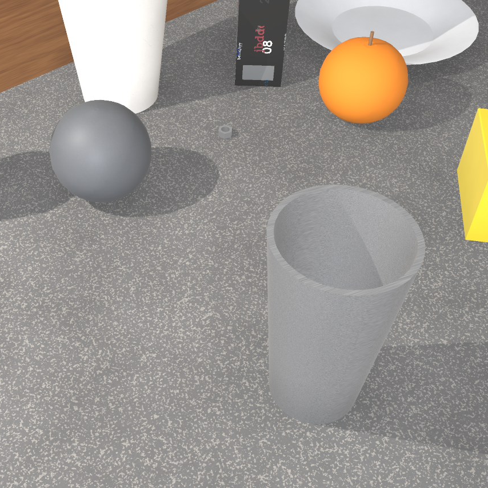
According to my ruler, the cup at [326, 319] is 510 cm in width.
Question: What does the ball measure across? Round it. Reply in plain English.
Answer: 6 cm, roughly.

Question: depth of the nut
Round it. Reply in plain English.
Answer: Estimated at 55 cm.

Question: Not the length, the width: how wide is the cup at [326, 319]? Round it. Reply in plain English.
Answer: That 510 cm doesn't fit this picture. I'd estimate 6 cm.

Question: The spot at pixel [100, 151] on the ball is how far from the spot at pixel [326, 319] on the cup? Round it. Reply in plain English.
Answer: Roughly 20 cm.

